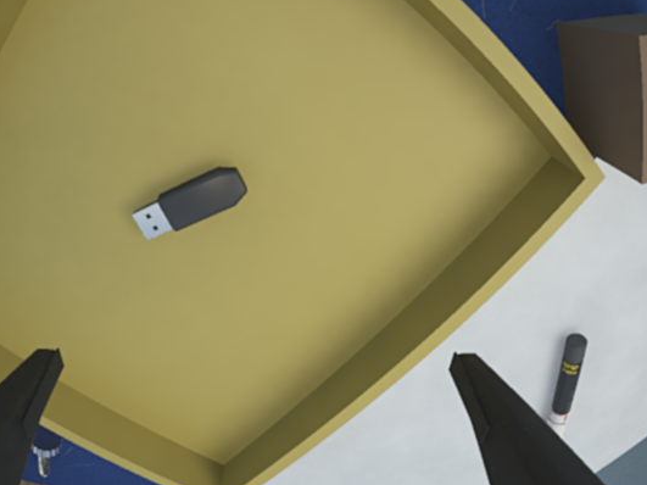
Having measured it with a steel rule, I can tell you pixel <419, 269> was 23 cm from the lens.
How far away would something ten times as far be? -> It works out to 230 cm.
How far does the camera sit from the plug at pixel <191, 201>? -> The z-distance from the camera to the plug at pixel <191, 201> is 19 cm.
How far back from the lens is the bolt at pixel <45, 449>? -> The z-distance from the camera to the bolt at pixel <45, 449> is 24 cm.
